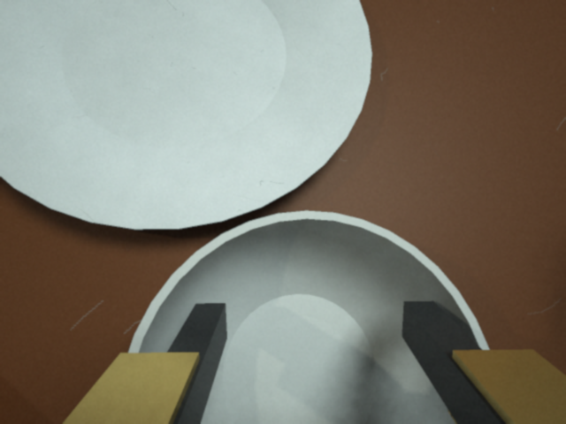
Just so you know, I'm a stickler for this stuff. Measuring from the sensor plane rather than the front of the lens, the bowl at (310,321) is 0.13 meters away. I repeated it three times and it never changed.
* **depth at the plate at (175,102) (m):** 0.153
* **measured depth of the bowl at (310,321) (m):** 0.13
